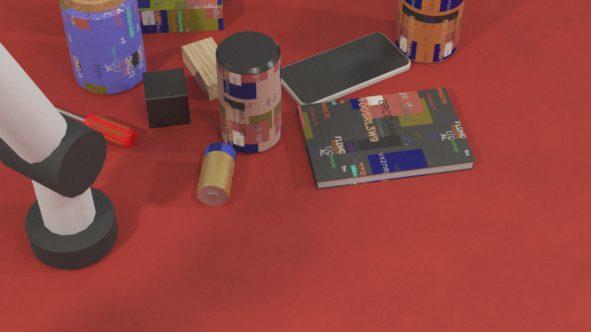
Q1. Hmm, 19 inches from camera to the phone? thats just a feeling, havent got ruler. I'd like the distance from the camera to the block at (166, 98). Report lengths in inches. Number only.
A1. 42.5

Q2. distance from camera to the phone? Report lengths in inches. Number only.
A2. 45.8

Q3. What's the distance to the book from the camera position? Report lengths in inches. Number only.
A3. 42.6

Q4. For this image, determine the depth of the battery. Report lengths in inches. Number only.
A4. 40.1

